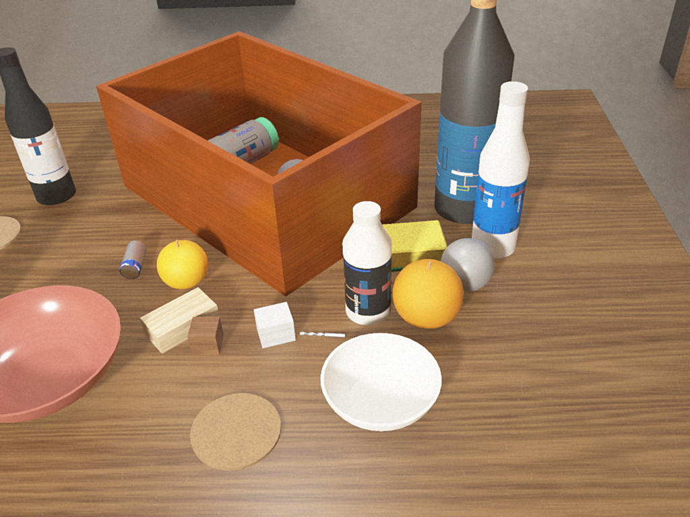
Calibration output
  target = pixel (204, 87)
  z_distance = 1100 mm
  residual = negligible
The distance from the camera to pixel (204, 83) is 1097 mm.
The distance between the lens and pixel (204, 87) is 1100 mm.
